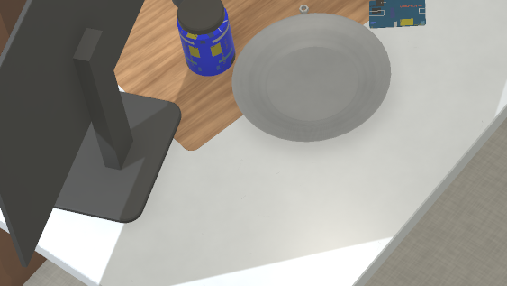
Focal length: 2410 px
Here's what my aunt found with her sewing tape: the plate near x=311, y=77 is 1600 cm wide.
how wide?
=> About 24 cm, going by the photo. Is 1600 cm a typo?
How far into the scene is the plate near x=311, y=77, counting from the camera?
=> Around 364 cm
